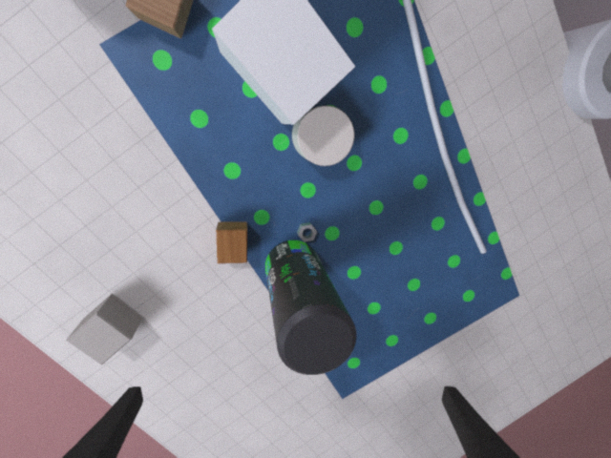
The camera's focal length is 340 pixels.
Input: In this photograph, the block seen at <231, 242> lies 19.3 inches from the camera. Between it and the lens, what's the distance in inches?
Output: 19.3
